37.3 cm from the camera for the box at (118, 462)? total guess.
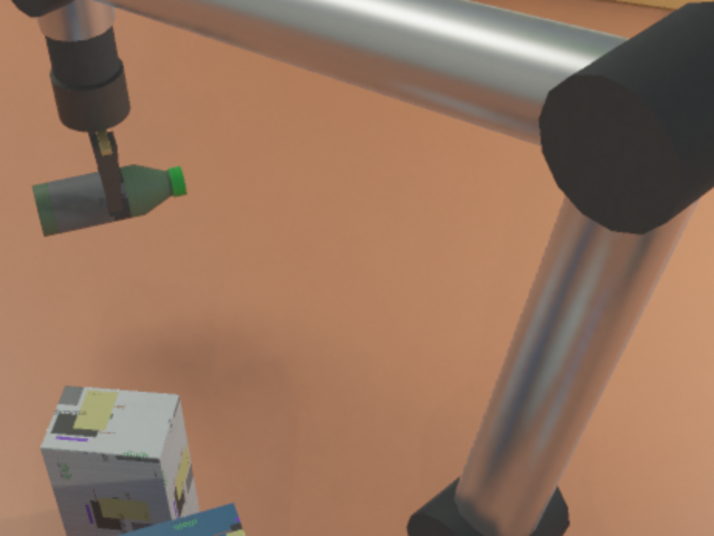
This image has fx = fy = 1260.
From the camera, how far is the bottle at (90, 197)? Maybe 120.2 cm.
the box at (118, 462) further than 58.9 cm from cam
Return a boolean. true
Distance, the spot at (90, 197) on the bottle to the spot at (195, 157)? I get 33 cm.
